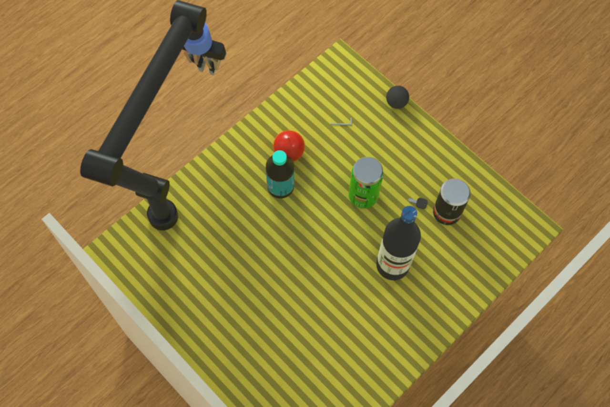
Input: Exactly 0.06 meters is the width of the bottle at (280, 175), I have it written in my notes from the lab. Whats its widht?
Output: 0.06 meters
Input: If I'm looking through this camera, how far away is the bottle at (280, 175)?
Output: 1.79 meters
